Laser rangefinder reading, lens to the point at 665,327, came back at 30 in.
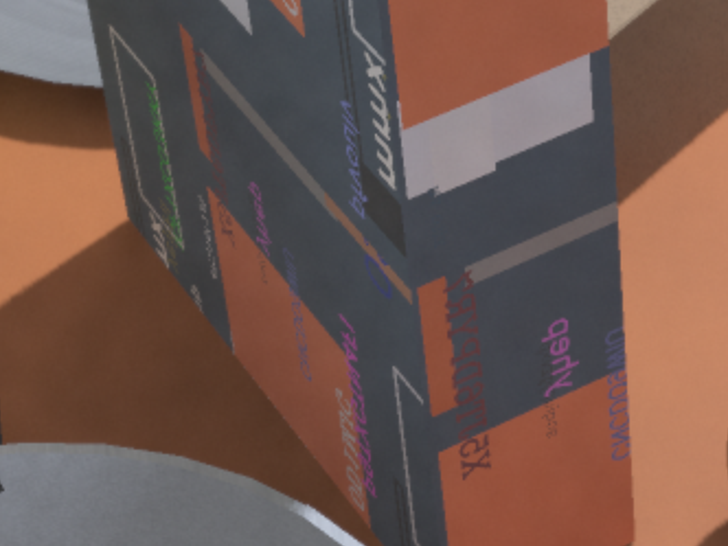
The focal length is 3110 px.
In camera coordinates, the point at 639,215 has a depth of 31 in.
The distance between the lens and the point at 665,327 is 30 in.
